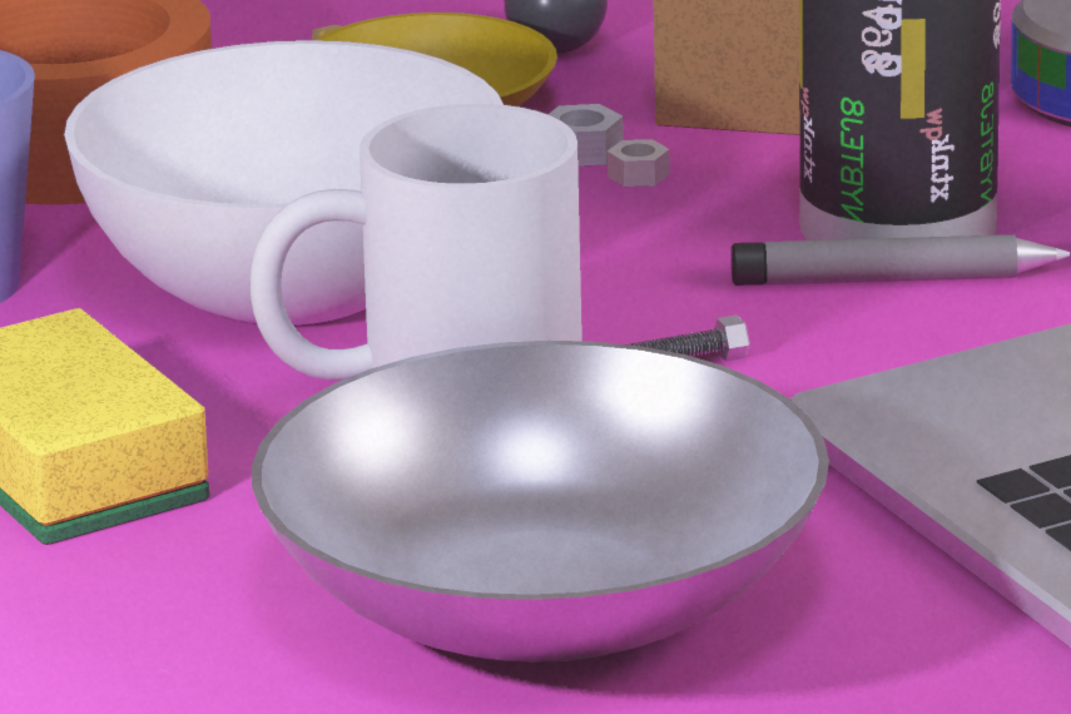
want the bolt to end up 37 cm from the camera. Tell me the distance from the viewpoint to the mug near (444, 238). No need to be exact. 144 cm
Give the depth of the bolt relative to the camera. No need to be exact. 153 cm
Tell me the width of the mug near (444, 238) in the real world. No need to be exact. 10 cm
